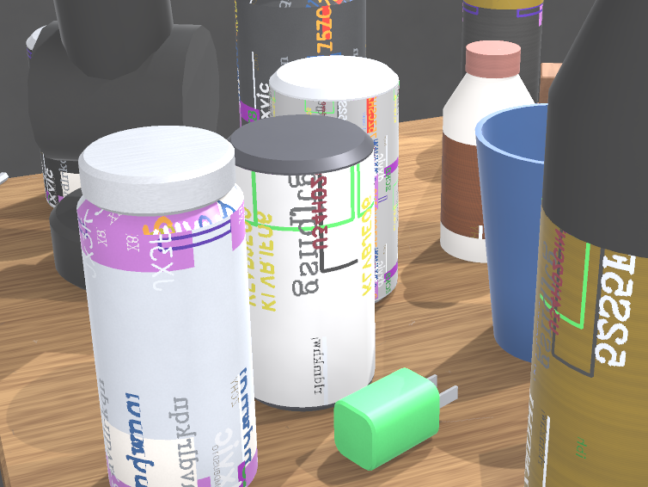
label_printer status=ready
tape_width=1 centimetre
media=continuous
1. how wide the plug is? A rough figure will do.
I'd say 3 centimetres.
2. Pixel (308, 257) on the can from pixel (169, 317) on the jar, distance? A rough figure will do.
The distance is about 9 centimetres.
